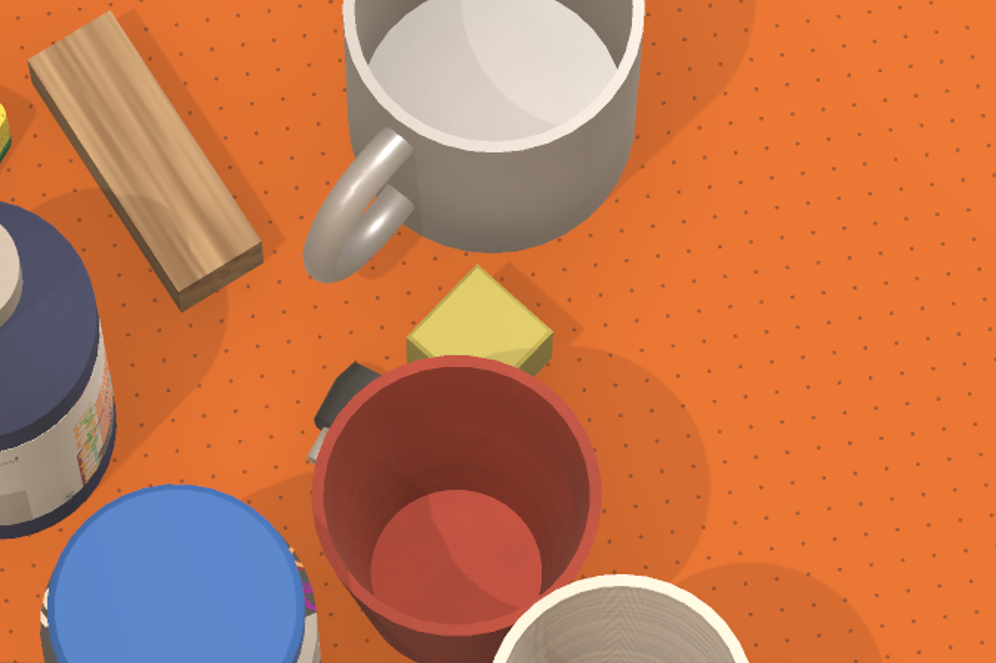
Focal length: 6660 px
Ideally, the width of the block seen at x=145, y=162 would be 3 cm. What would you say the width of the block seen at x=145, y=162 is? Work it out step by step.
Distance: about 177.6 cm
Opposite edges: (102, 189), (190, 131)
Size in the image = sqrt((190 - 102)^2 + (189 - 131)^2) = 105 px
Actual size = distance * size in the image / focal length = 177.6 * 105 / 6660 = 2.8 cm
